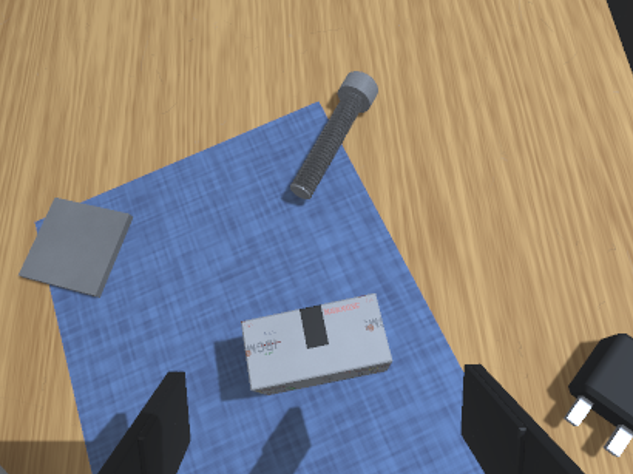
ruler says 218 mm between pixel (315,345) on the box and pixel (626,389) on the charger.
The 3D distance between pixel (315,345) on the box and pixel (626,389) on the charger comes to 218 mm.
